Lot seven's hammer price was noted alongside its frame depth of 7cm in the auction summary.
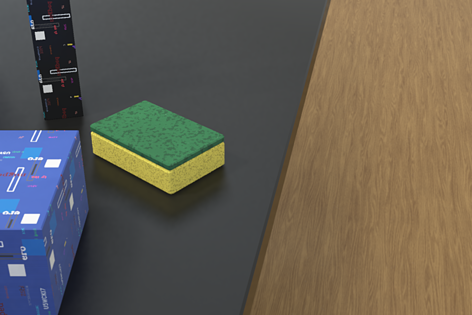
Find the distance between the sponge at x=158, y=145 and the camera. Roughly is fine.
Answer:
Relative to the camera, the sponge at x=158, y=145 sits at a depth of 62cm.
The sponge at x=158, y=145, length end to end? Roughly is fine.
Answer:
The span of the sponge at x=158, y=145 along its longest direction is 11cm.
